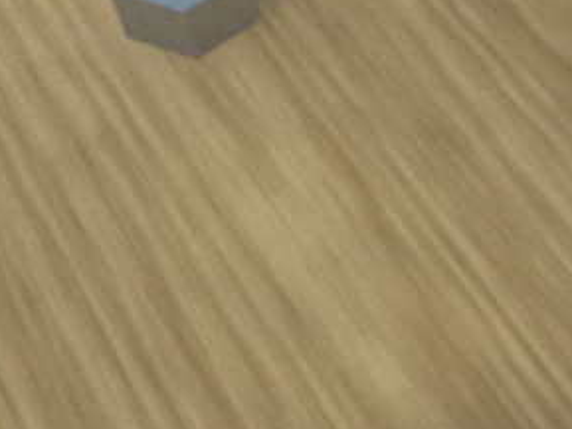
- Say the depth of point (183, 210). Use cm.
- It's roughly 14.7 centimeters from the lens.
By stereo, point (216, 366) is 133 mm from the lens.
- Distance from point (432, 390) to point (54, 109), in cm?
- It comes to 8.5 centimeters.
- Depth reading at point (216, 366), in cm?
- You said it's 13.3 centimeters.
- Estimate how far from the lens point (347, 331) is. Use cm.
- The depth is 13.4 centimeters.
